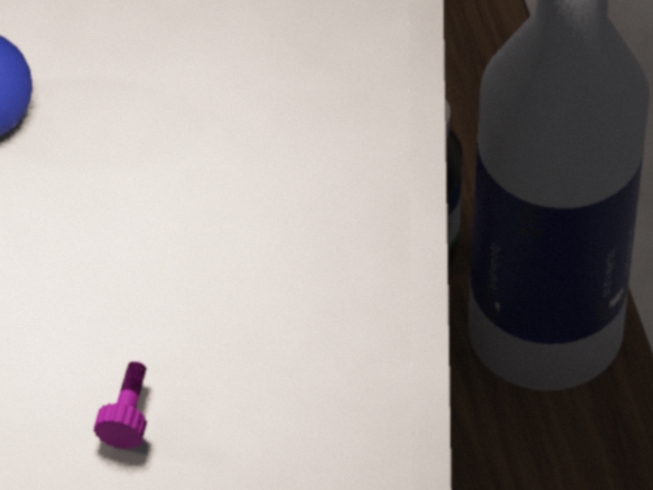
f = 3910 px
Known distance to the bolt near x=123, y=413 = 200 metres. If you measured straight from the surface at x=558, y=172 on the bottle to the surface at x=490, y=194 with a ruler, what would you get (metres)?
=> They're about 0.05 metres apart.
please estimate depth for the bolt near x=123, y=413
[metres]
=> 200 metres can't be right. It looks like about 1.45 metres.
